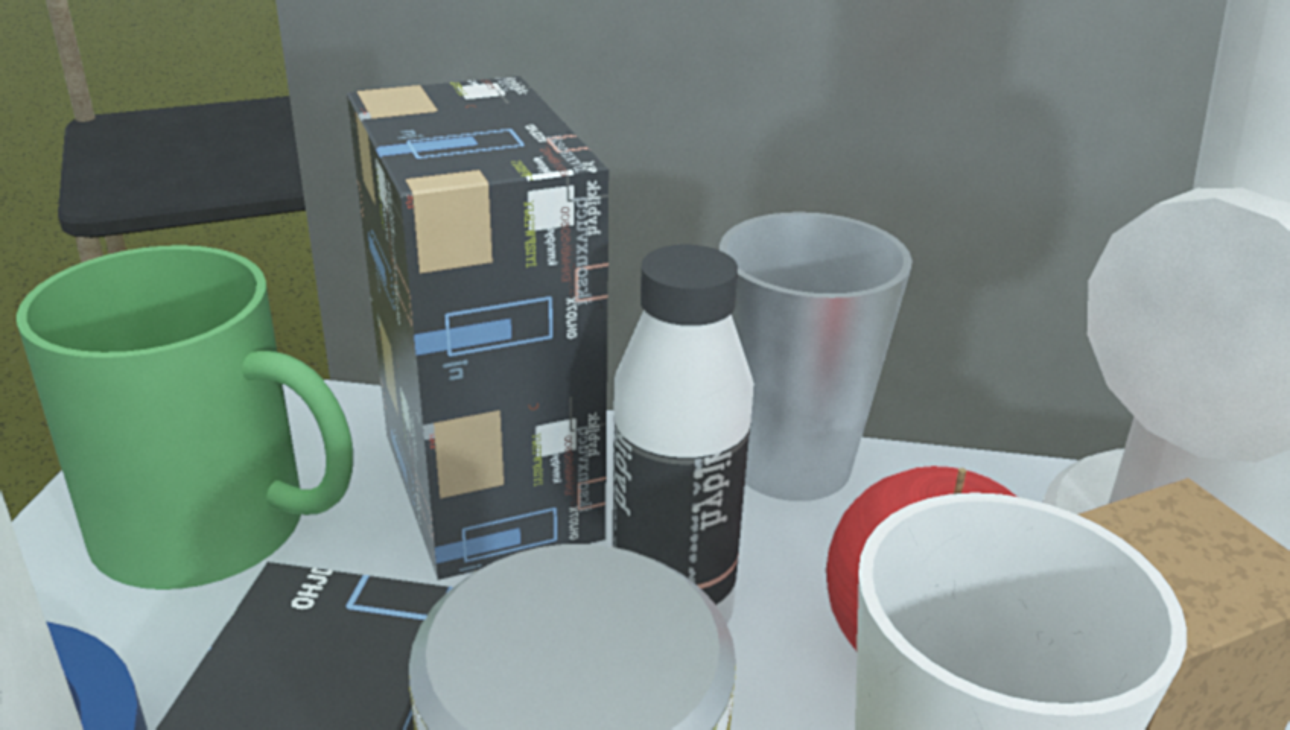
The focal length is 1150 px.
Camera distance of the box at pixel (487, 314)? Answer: The camera is 15.1 inches from the box at pixel (487, 314).
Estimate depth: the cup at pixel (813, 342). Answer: Maybe 16.9 inches.
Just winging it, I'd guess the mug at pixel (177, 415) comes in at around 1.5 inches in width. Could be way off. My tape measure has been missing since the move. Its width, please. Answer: The mug at pixel (177, 415): about 3.7 inches.
